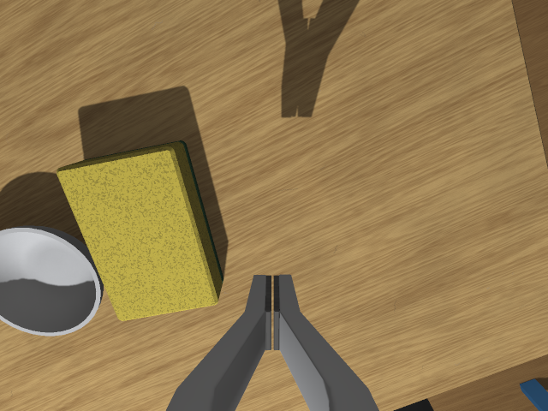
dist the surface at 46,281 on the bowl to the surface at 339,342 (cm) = 23.5
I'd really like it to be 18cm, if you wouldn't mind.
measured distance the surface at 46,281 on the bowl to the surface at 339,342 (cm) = 23.5
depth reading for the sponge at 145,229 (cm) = 19.2
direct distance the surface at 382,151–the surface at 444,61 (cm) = 6.5
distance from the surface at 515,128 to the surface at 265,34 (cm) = 17.5
